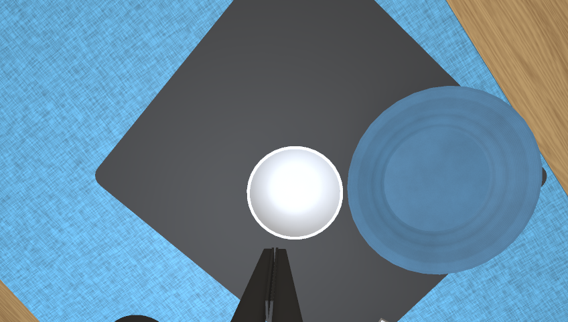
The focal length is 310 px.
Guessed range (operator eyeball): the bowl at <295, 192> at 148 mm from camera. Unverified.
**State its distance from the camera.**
348 mm.

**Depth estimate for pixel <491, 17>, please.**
1046 mm.

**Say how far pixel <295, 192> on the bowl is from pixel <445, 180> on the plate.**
164 mm.

